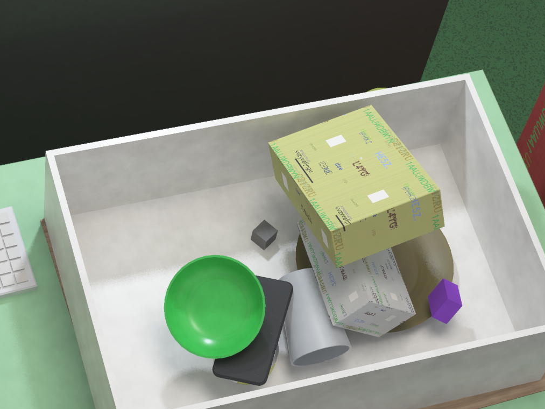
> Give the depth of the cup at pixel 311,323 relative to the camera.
About 227 cm.
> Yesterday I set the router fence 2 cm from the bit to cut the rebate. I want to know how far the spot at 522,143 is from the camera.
About 288 cm.
